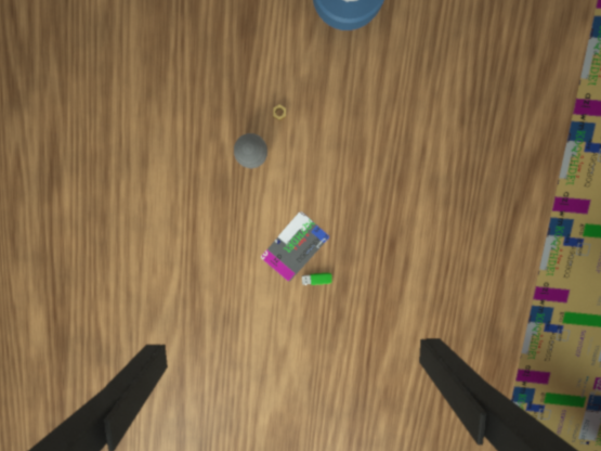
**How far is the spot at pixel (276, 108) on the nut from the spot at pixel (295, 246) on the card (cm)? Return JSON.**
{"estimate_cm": 18.2}

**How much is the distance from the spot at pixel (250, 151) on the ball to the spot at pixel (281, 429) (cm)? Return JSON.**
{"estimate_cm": 40.9}

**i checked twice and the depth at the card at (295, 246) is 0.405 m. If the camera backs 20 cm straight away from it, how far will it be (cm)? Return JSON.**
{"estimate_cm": 60.5}

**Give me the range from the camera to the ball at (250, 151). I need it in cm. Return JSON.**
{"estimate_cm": 35.3}

